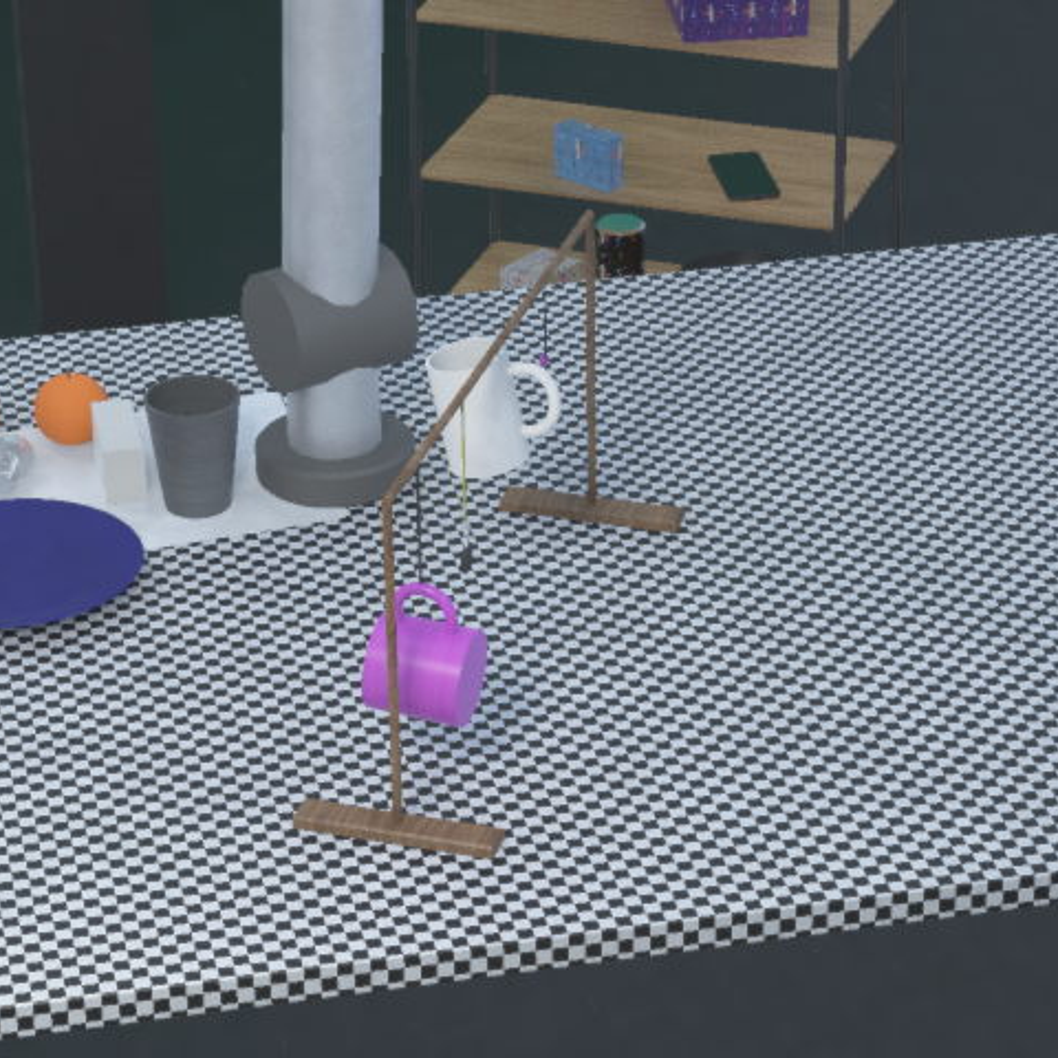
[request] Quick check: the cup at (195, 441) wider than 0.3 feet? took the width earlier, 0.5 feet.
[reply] yep
